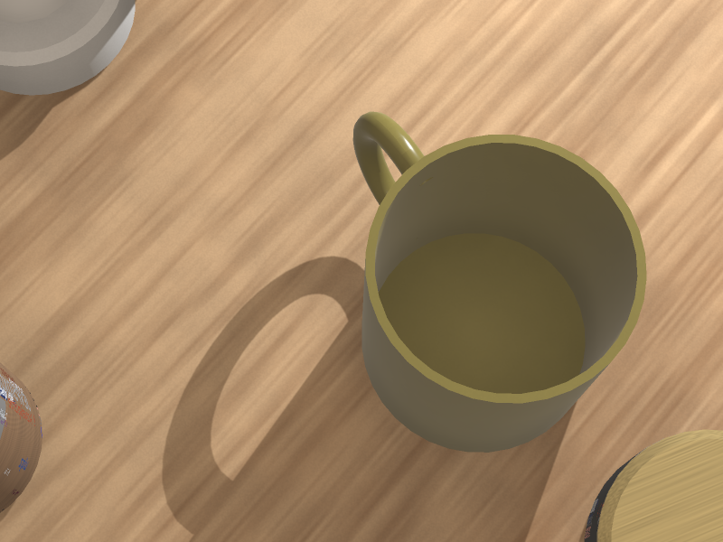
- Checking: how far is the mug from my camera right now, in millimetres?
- around 513 millimeters
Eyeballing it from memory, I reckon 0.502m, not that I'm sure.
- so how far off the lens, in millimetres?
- around 513 millimeters
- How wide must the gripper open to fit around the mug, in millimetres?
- around 90 millimeters
